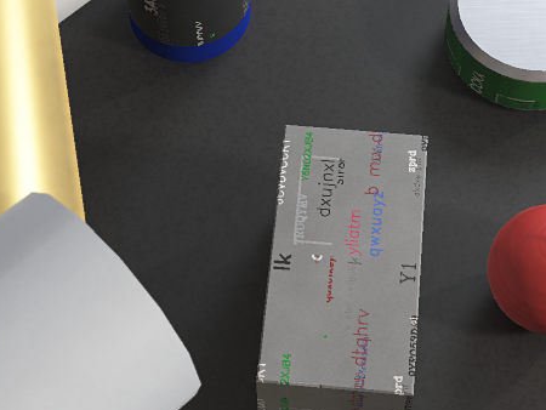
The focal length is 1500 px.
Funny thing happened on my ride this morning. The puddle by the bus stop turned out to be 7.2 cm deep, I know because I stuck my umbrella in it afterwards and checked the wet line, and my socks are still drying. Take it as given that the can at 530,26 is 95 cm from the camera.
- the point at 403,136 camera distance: 85.6 cm
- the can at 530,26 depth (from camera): 95 cm
